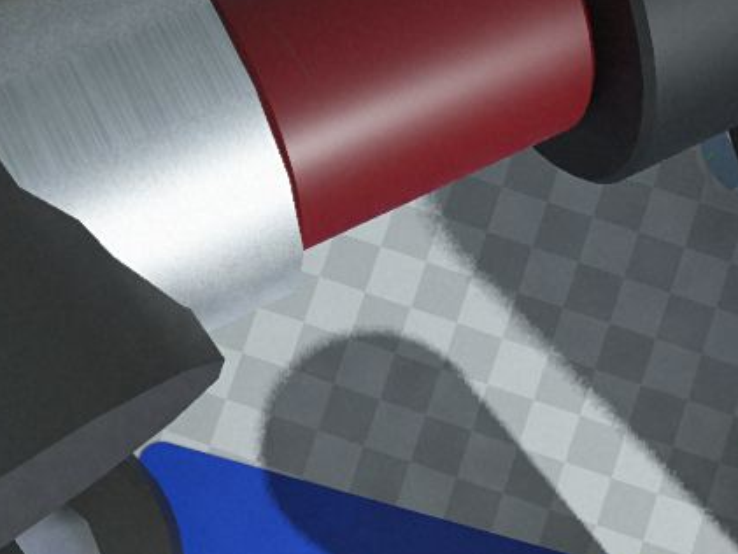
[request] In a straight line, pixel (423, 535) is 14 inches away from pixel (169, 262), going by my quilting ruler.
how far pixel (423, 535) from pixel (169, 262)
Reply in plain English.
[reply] That's given as 14 inches.
